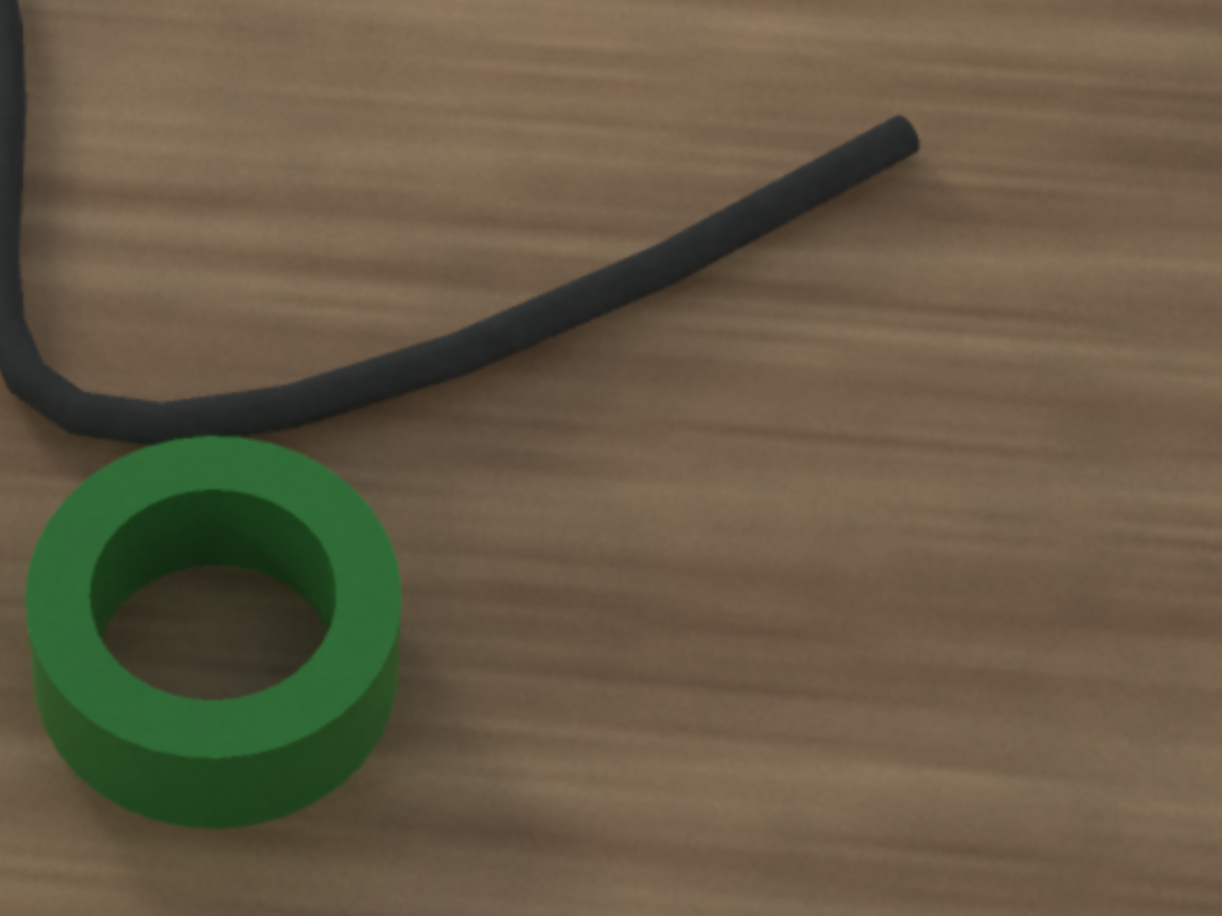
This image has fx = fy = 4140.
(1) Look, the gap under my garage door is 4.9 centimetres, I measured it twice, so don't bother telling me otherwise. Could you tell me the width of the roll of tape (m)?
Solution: 0.047
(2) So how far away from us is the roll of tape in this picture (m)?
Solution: 0.551
